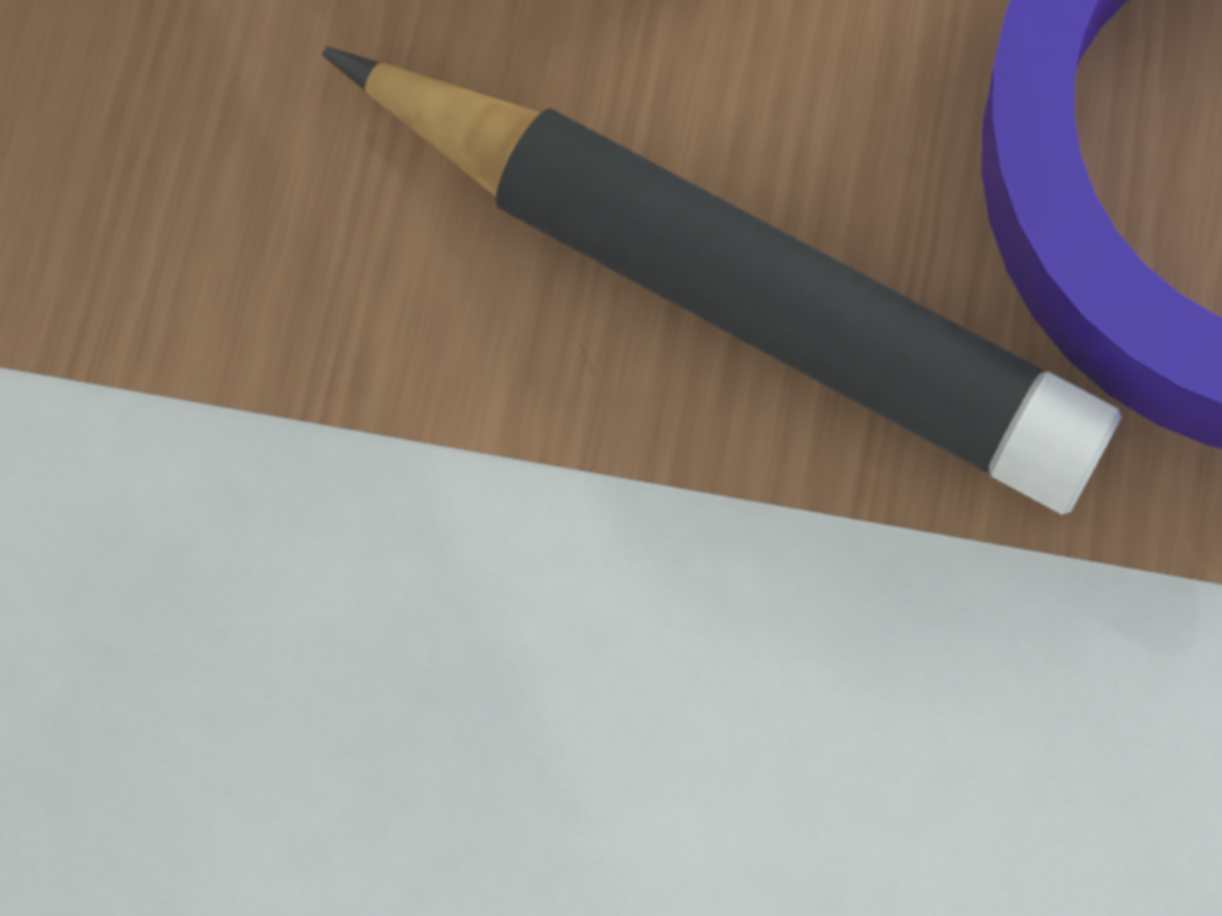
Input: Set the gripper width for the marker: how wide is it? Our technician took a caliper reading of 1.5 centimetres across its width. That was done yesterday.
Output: 1.5 centimetres.
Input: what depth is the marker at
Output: 29.8 centimetres.
